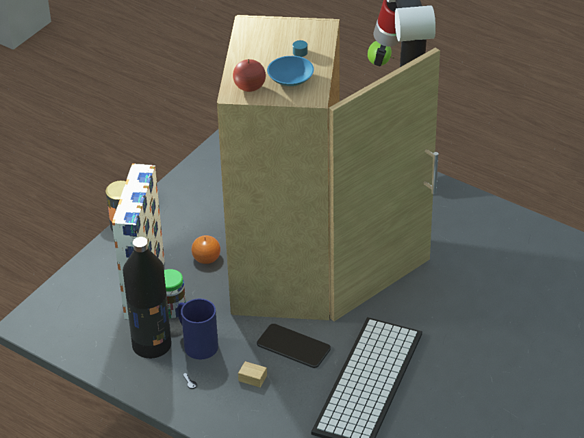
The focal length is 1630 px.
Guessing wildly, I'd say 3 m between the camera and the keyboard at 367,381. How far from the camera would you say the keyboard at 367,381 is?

3.53 m.

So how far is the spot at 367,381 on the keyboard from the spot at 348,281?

0.24 m.

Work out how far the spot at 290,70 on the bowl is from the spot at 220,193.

0.71 m.

